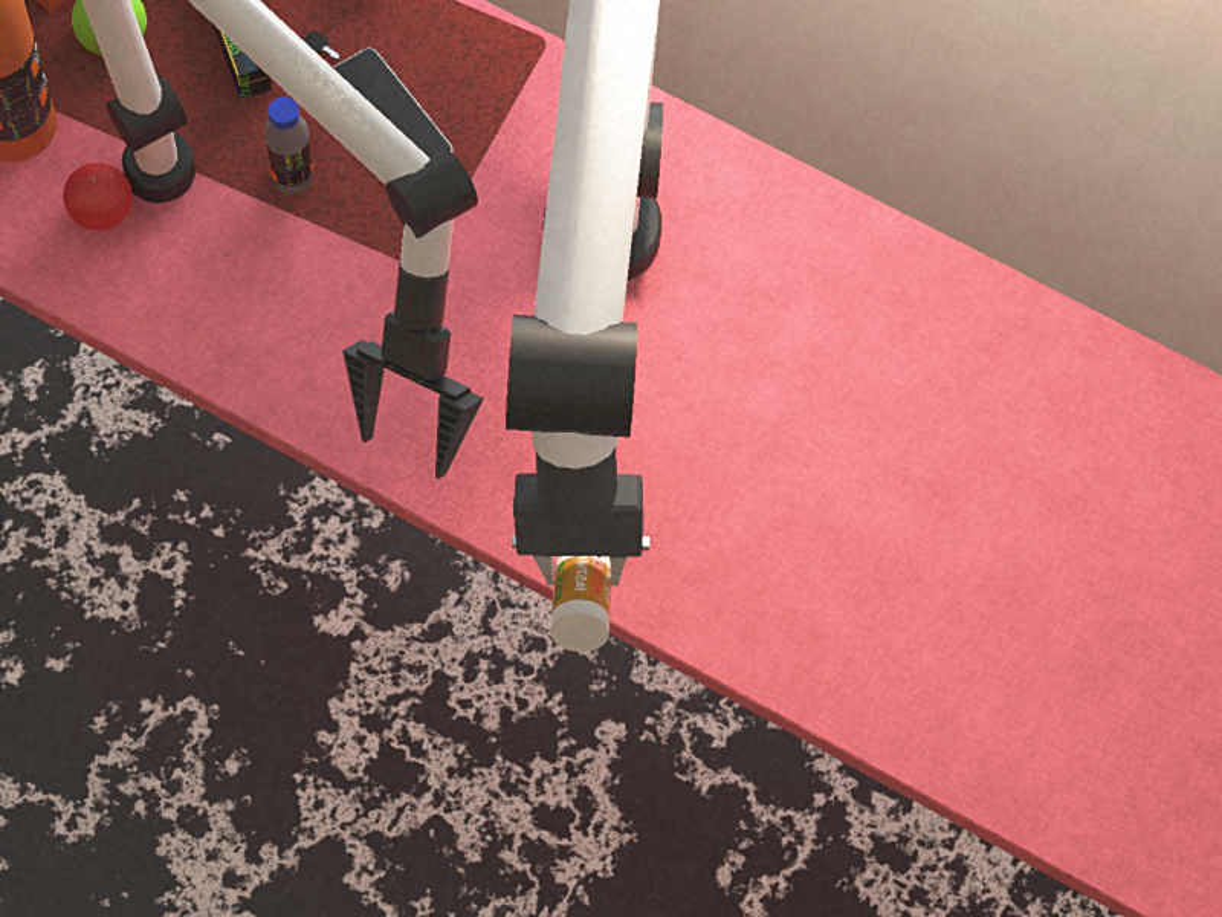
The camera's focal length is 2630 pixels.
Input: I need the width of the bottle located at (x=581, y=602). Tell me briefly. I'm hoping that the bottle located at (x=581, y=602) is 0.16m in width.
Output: I'd estimate 0.05m.
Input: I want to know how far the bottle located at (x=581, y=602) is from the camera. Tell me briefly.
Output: About 2.25m.
